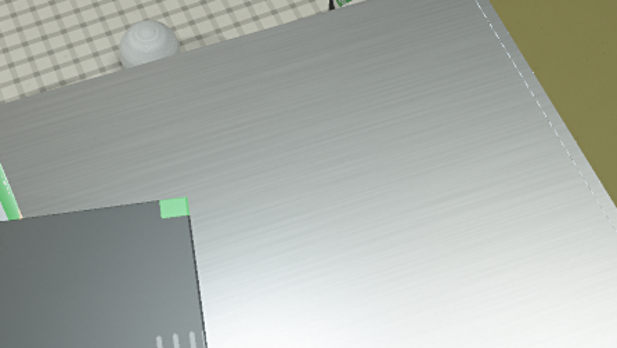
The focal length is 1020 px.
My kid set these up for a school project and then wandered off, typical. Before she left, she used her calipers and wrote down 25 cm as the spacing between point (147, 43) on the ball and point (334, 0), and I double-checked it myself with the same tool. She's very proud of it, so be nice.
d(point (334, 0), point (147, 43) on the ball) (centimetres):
25
